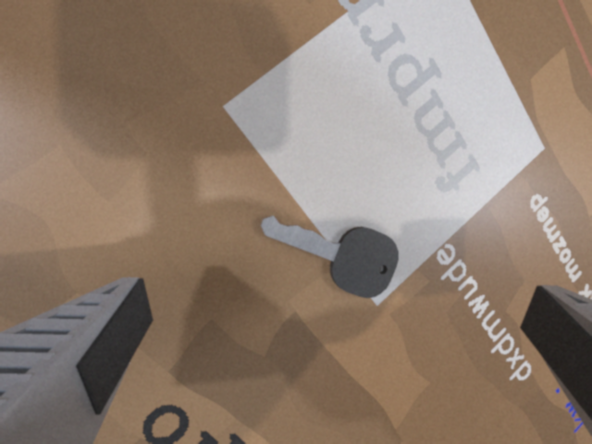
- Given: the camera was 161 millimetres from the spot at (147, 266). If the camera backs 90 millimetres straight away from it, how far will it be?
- 251 millimetres
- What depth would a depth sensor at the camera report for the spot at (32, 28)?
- 139 millimetres
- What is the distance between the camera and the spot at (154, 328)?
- 165 millimetres
